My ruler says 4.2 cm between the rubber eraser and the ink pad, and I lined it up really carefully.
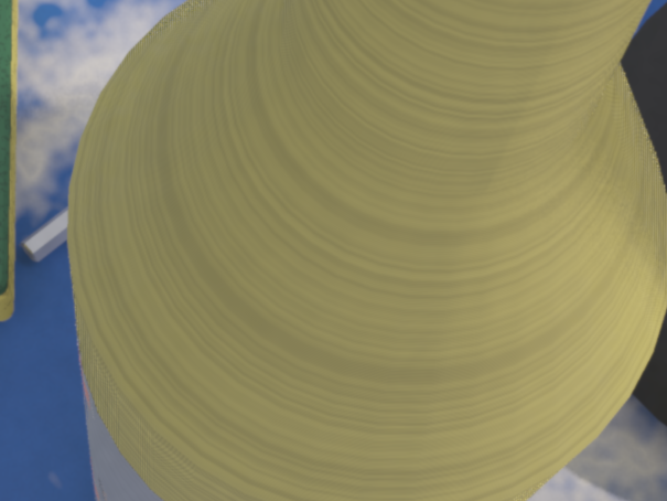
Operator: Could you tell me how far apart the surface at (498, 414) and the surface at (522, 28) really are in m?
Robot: 0.069
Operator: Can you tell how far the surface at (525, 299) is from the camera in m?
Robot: 0.18
